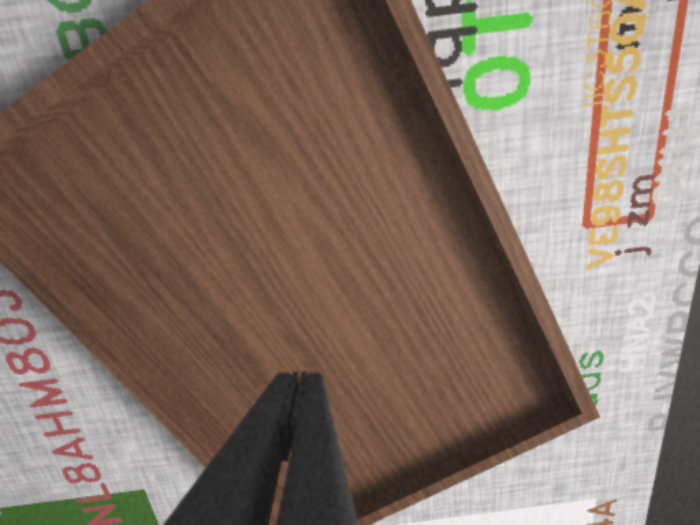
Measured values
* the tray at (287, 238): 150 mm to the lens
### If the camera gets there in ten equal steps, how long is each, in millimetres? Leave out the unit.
15

